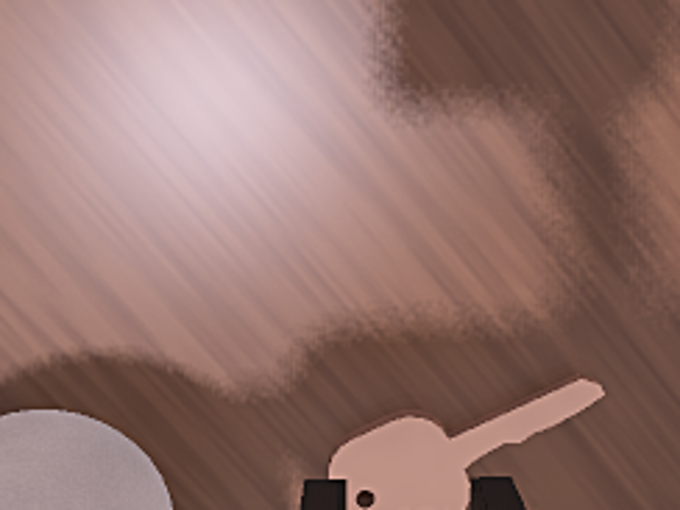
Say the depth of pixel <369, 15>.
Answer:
approximately 144 mm
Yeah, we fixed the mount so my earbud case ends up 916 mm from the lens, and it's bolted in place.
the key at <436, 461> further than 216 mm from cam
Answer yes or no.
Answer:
no
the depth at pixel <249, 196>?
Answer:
approximately 153 mm
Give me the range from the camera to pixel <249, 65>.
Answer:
approximately 147 mm
